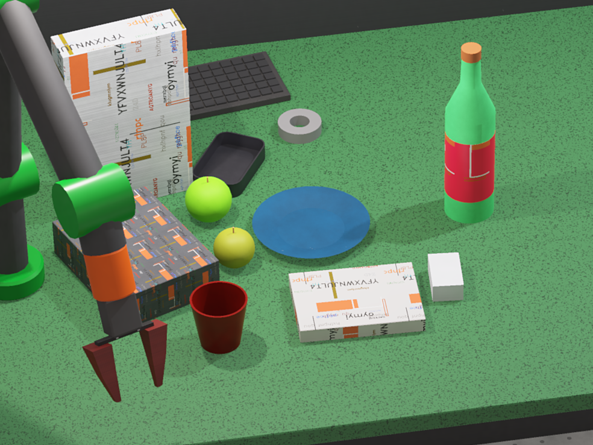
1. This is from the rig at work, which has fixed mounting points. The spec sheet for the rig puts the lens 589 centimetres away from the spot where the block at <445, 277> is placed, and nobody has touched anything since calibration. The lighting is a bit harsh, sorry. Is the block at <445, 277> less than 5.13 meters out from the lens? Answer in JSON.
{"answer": false}
